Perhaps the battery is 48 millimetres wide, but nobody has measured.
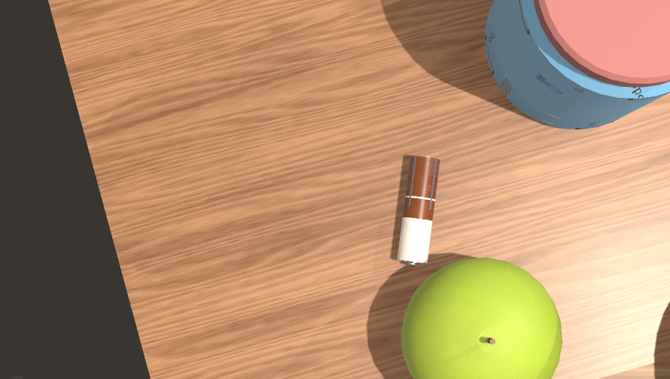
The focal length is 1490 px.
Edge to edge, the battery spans 14 millimetres.
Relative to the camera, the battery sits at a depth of 699 millimetres.
